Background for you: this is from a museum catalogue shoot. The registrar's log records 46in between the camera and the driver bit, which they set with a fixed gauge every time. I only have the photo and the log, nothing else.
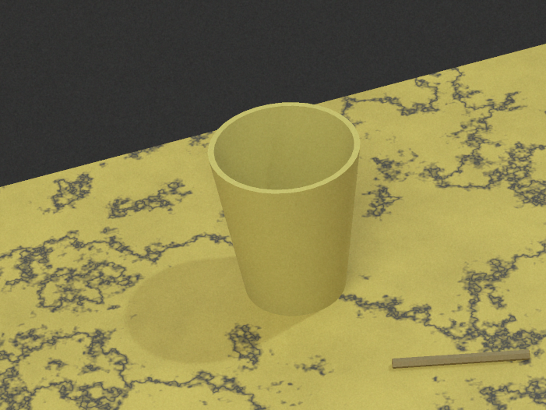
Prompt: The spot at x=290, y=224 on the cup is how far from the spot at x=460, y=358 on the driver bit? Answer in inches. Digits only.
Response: 5.2

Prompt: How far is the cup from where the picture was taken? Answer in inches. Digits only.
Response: 45.5

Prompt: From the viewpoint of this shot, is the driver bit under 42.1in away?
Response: no

